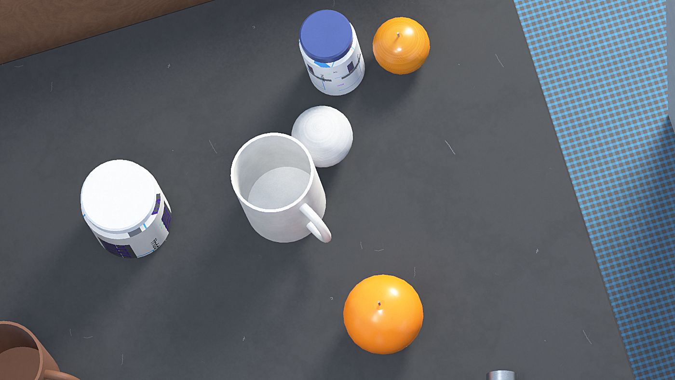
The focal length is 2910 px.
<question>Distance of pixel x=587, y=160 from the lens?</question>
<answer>4.05 metres from the camera.</answer>
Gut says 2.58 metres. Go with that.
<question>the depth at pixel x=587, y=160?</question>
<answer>Its depth is about 4.05 metres.</answer>
